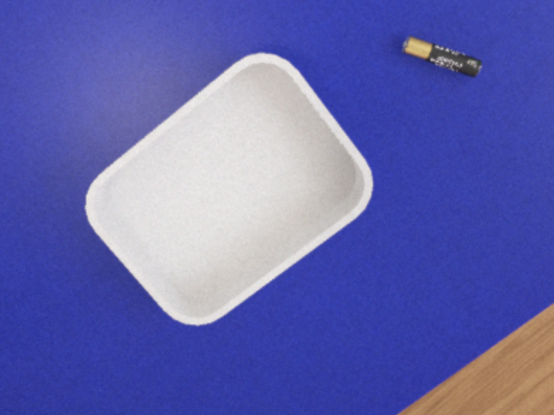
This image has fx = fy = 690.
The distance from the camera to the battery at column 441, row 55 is 40.1 centimeters.
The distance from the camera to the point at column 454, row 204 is 43.2 centimeters.
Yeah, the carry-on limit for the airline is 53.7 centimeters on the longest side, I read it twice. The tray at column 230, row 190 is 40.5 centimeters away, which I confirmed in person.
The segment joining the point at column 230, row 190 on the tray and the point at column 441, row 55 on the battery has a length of 13.8 centimeters.
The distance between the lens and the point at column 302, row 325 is 42.9 centimeters.
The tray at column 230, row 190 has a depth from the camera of 40.5 centimeters.
